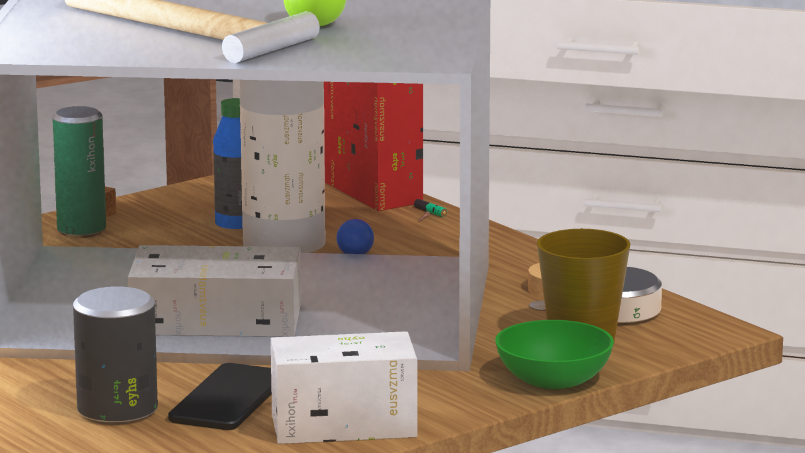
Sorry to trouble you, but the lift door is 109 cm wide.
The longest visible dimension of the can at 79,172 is 14 cm.
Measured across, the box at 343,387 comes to 13 cm.
